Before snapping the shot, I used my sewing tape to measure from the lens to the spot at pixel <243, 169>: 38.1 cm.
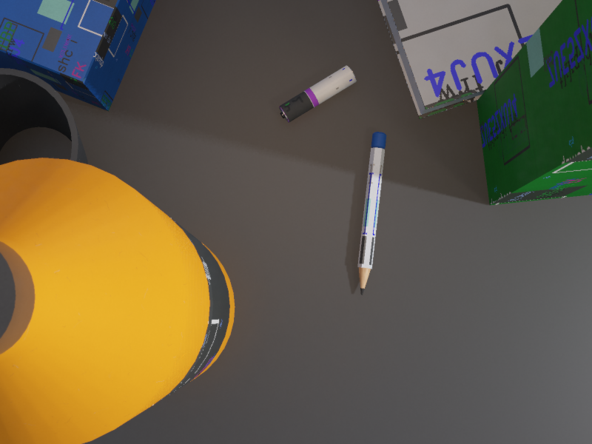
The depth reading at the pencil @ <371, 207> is 37.4 cm.
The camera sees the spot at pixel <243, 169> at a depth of 38.1 cm.
